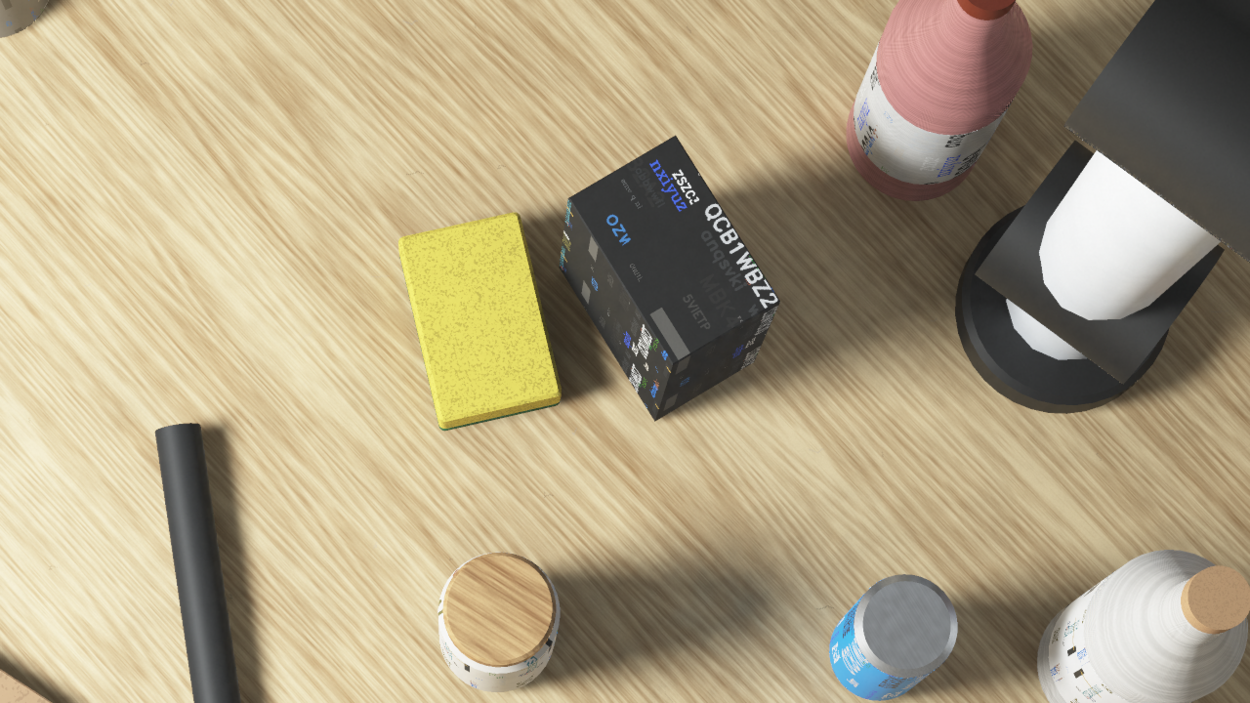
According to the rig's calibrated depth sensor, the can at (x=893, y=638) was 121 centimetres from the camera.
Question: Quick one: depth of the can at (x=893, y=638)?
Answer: According to the information above, 121 centimetres.

